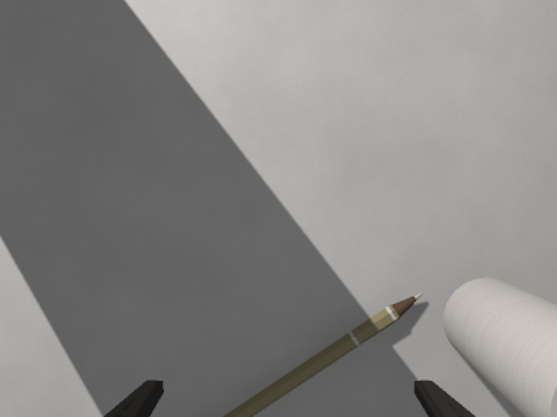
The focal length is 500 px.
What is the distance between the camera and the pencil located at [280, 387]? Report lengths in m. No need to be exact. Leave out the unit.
0.21
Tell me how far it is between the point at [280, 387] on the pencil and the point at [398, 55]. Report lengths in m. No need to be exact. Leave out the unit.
0.15
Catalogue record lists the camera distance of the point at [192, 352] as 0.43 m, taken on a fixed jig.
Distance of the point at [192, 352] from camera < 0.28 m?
nope
